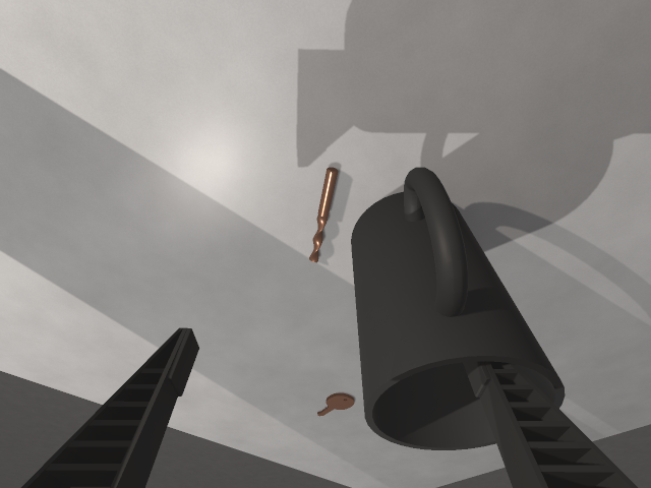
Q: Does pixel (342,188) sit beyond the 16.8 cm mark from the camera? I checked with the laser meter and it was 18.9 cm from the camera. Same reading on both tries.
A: yes
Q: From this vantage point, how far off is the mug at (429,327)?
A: about 11.4 cm
